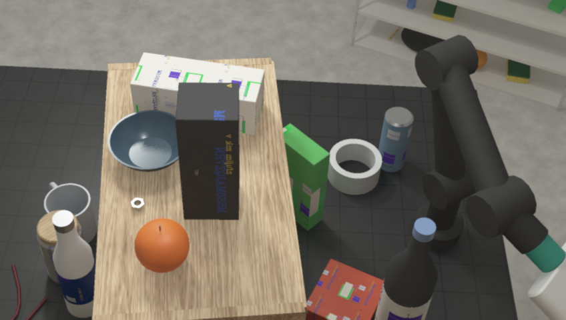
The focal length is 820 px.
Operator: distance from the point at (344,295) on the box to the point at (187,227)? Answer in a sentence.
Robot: Measured in 3D, the distance from the point at (344,295) on the box to the point at (187,227) is 372 millimeters.
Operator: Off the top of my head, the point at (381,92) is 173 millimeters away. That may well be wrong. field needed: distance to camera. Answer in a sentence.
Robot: The distance from the camera to the point at (381,92) is 1747 millimeters.
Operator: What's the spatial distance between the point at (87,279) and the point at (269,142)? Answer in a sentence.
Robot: The vector from the point at (87,279) to the point at (269,142) has a length of 365 millimeters.
